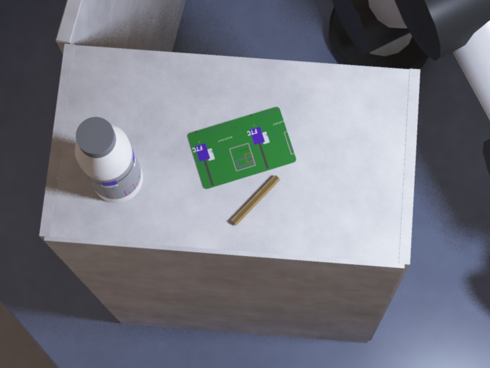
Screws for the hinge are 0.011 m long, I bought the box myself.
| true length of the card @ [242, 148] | 0.086 m |
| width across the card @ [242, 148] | 0.053 m |
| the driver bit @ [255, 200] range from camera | 1.1 m |
